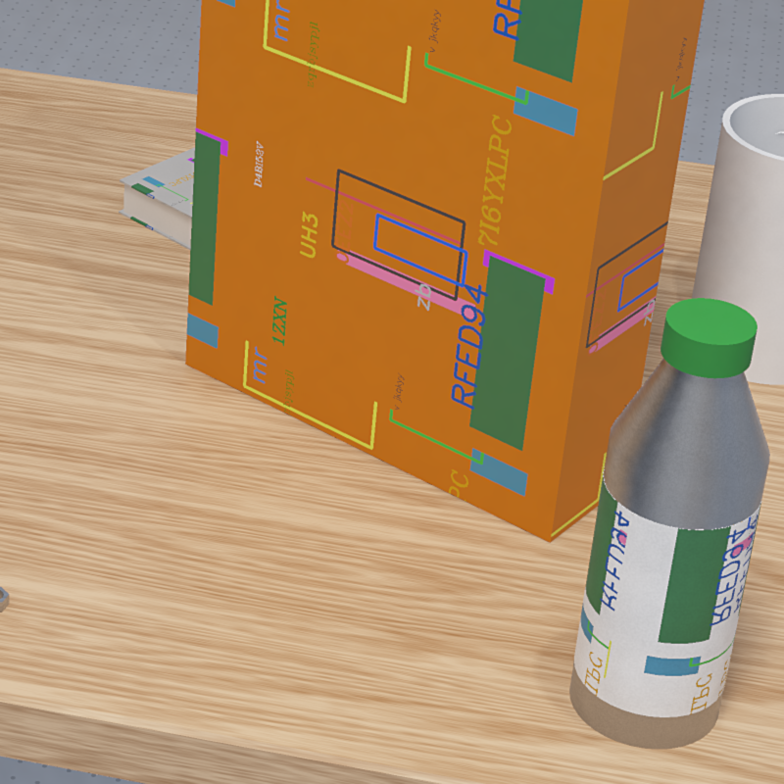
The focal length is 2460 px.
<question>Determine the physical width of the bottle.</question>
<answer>The physical width of the bottle comes out to 5.3 cm.</answer>
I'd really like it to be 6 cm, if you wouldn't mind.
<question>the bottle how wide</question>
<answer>The bottle measures 5.3 cm across.</answer>
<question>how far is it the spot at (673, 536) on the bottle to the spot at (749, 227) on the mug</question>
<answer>The direct distance between the spot at (673, 536) on the bottle and the spot at (749, 227) on the mug works out to 26.7 cm.</answer>
